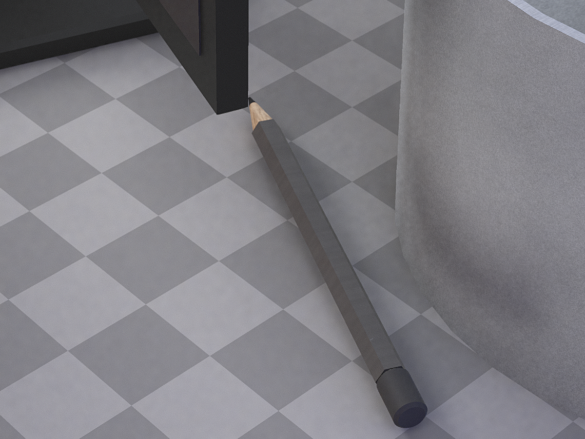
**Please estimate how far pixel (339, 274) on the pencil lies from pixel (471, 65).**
approximately 3.4 in

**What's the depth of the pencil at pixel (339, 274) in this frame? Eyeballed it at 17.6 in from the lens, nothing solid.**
approximately 18 in

